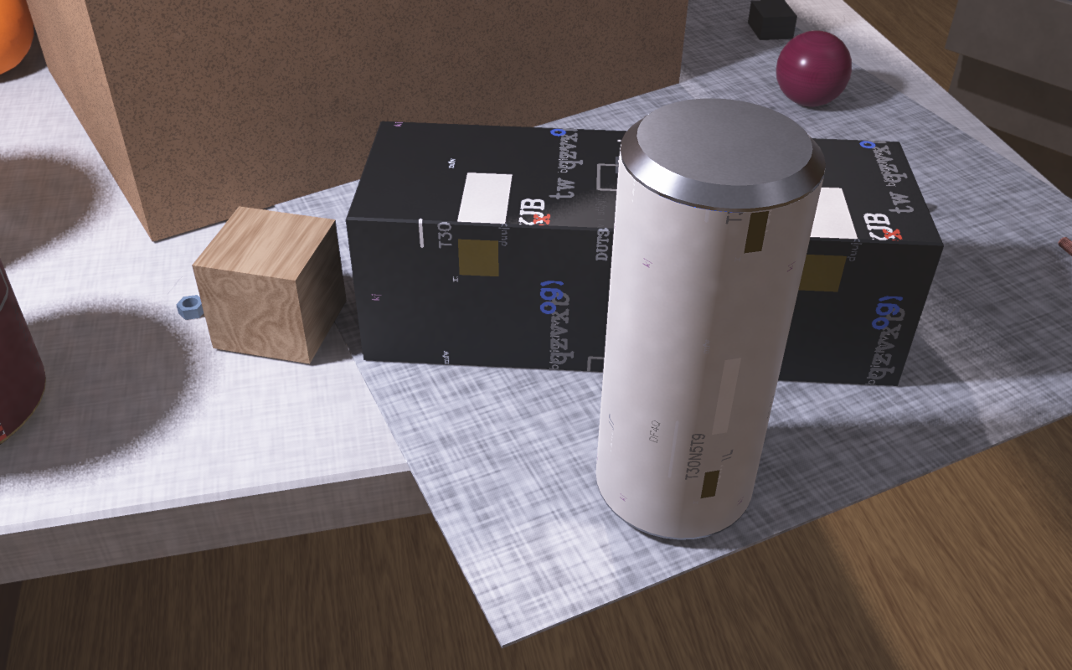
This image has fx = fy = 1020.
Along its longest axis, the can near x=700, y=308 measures 14cm.
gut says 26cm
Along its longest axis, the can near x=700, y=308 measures 14cm.
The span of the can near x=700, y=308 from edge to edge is 5cm.
